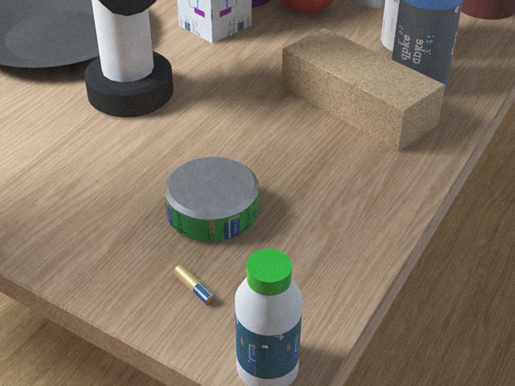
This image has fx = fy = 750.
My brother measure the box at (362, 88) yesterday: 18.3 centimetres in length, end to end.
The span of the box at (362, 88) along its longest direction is 18.3 centimetres.
